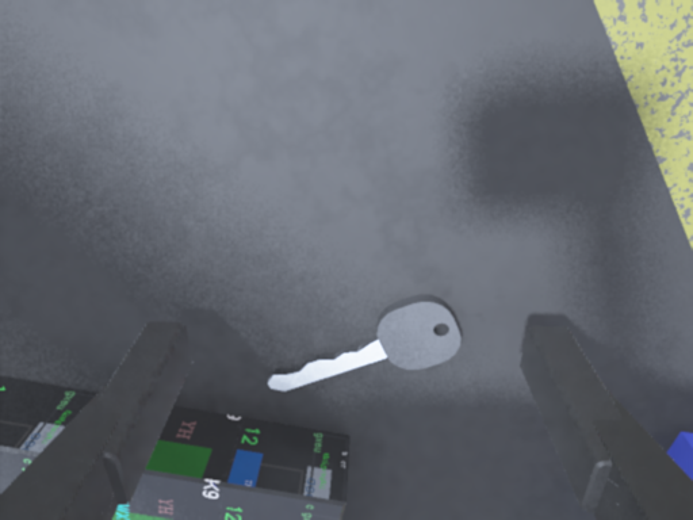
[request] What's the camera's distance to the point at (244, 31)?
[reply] The point at (244, 31) has a depth from the camera of 10 cm.
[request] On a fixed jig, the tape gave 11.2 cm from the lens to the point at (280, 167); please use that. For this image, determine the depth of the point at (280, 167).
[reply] In camera coordinates, the point at (280, 167) has a depth of 11.2 cm.
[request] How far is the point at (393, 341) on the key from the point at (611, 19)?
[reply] Straight-line distance, the point at (393, 341) on the key to the point at (611, 19): 8.4 cm.
